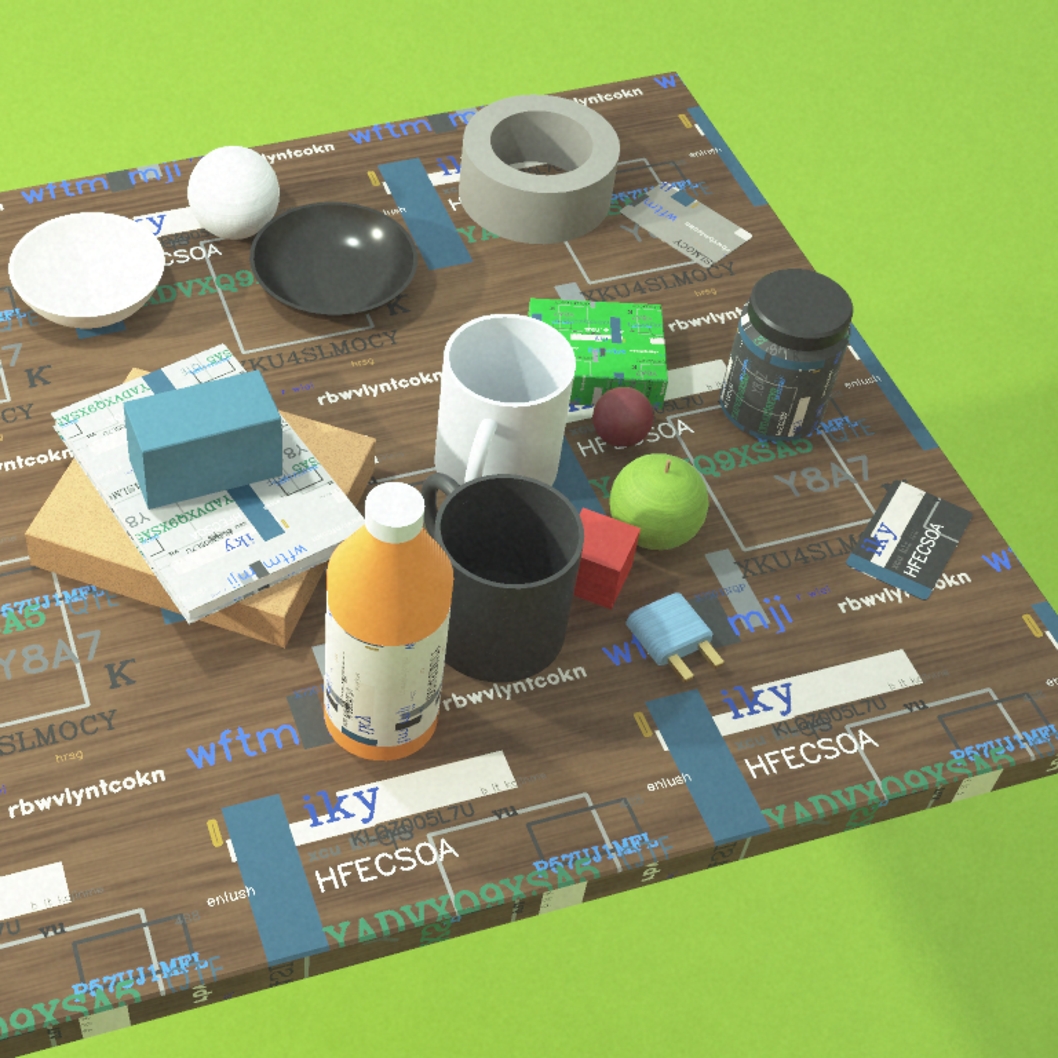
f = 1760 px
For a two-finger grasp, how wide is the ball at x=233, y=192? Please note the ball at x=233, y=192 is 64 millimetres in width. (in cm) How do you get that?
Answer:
True size ≈ 6.4 cm (your figure)
Answer: 6.4 cm
